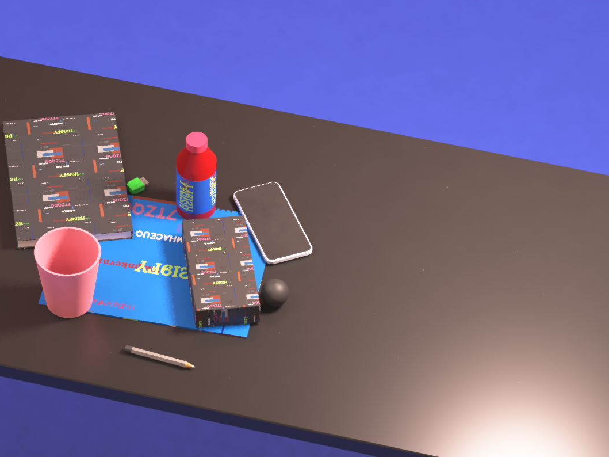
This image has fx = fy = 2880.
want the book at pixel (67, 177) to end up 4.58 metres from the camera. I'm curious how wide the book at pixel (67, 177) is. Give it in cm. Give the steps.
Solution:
Depth ≈ 416.7 cm
Opposite edges: (10, 186), (123, 173)
Span in the image = √((123 - 10)² + (186 - 173)²) = 114 px
Actual span = depth × span in the image / focal length = 416.7 × 114 / 2880 = 16.5 cm
